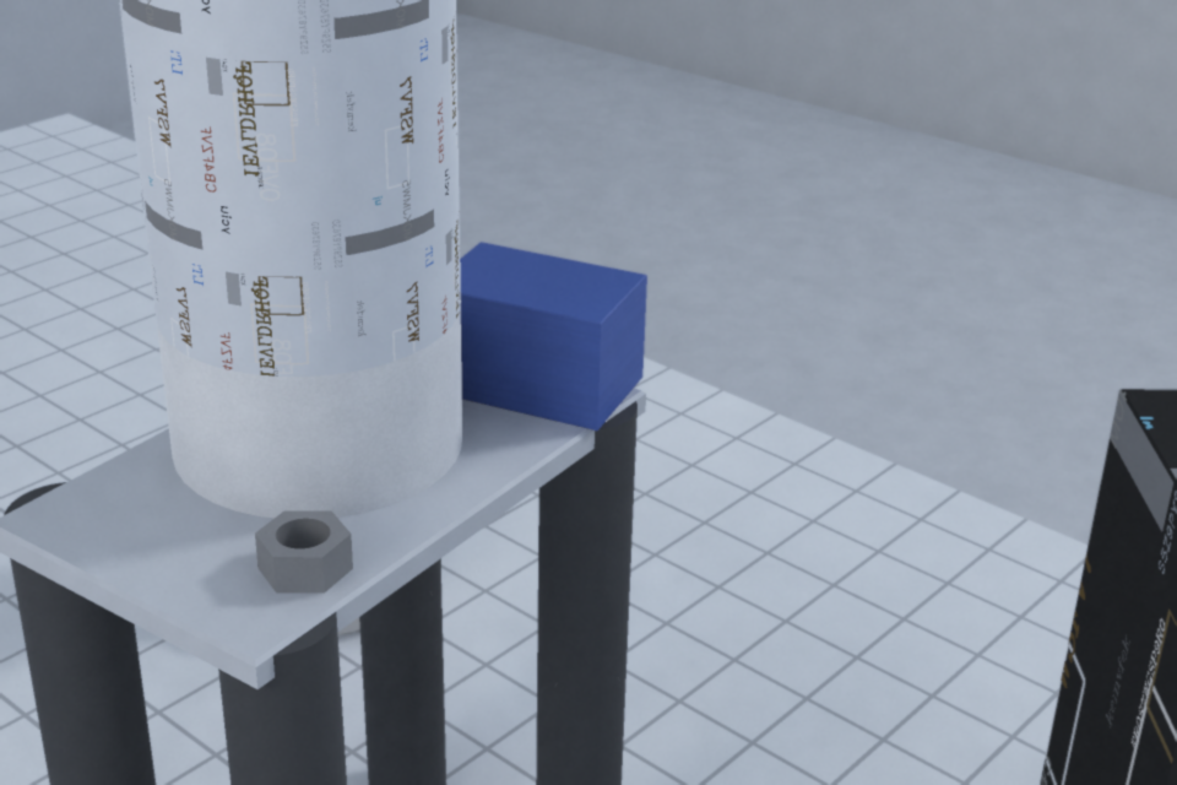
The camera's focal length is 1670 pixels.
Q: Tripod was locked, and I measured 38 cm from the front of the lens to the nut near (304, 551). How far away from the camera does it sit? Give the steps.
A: Depth ≈ 38.0 cm, as given
No estimate is needed, so the answer is 38.0 cm.
